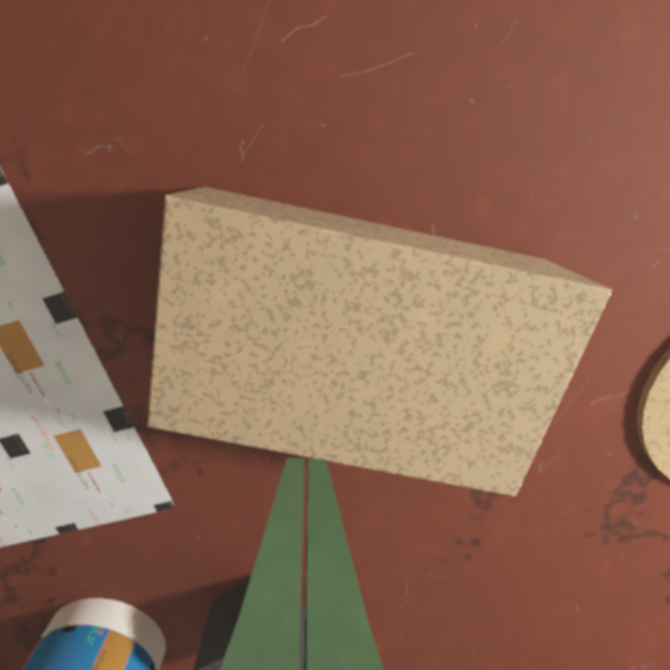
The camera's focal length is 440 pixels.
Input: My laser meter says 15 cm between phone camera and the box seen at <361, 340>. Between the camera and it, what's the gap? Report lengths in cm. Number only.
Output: 15
